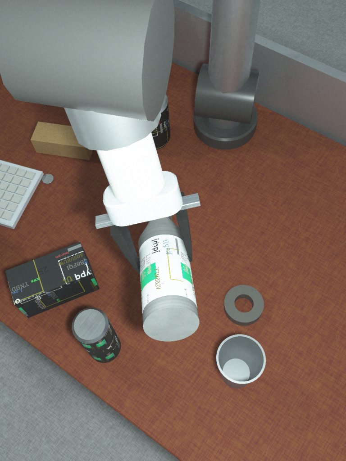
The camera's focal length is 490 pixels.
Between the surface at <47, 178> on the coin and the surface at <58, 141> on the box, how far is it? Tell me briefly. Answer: They're about 3 inches apart.
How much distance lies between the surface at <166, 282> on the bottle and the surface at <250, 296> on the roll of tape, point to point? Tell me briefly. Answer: I get 14.6 inches.
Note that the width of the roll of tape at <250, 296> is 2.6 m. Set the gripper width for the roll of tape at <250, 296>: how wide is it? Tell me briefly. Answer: I think there's been a mix-up: it looks like 2.6 inches, not 2.6 m.
